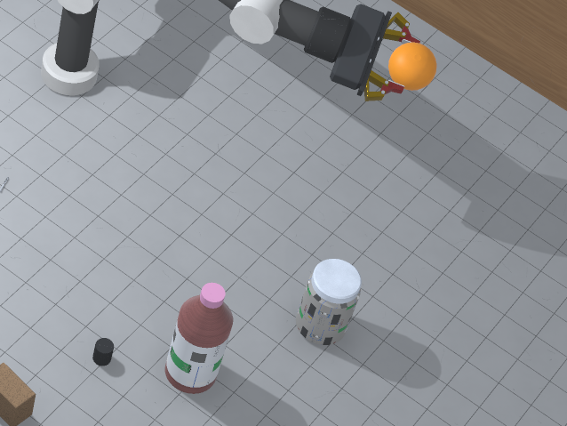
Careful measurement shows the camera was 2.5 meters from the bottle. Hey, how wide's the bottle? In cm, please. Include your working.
Distance from the camera = 250.0 cm (given)
Opposite edges: (174, 330), (226, 345)
Size in pixels = sqrt((226 - 174)^2 + (345 - 330)^2) = 54 px
Focal length: about 1950 px
Physical size = distance from the camera * size in pixels / focal length = 250.0 * 54 / 1950 = 6.9 cm
